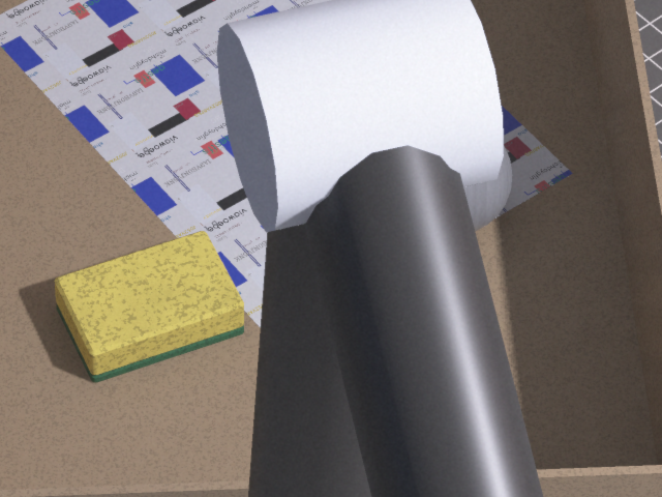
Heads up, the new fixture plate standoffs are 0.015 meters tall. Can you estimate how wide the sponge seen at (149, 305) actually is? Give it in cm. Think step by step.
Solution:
Distance from the camera ≈ 173.8 cm
Edge pixels: (133, 253), (167, 358)
Size in the image = √((167 - 133)² + (358 - 253)²) = 110 px
Focal length ≈ 3180 px
Real size = distance from the camera · size in the image / focal length = 173.8 · 110 / 3180 = 6.0 cm
